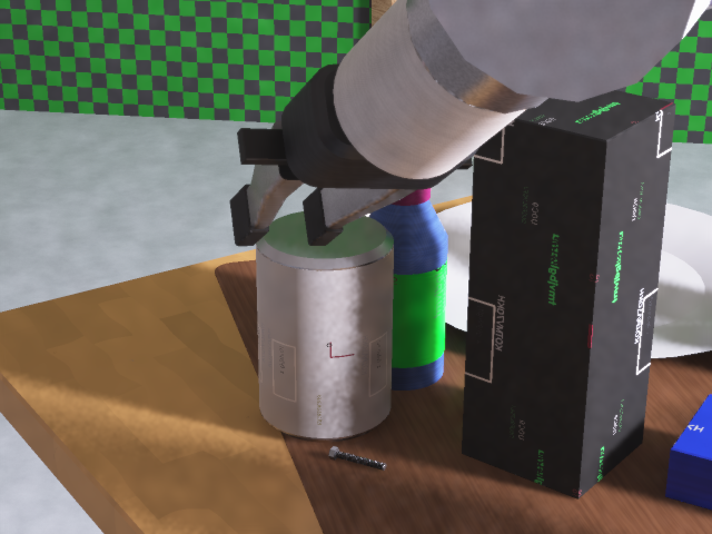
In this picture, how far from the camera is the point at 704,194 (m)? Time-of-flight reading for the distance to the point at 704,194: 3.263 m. The answer is 3.263 meters.
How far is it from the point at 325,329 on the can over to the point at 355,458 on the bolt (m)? I get 0.071 meters.
